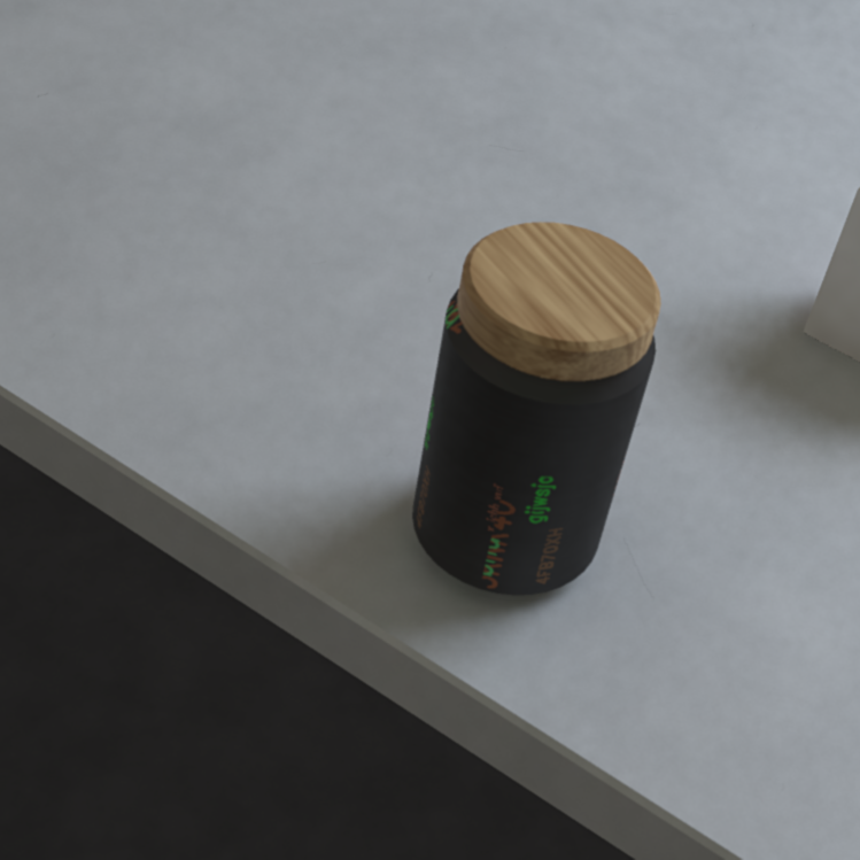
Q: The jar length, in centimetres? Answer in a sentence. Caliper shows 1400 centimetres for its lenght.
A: I think there's been a mix-up: it looks like 12 centimetres, not 1400 centimetres.
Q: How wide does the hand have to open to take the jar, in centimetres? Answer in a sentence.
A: It measures about 6.2 centimetres.
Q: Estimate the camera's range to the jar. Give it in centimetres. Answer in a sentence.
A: It's 43.8 centimetres away.
